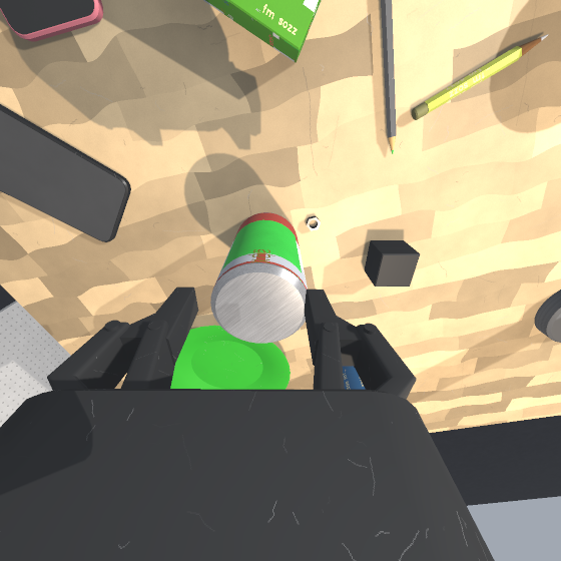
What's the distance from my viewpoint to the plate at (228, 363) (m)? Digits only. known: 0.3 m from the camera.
0.3

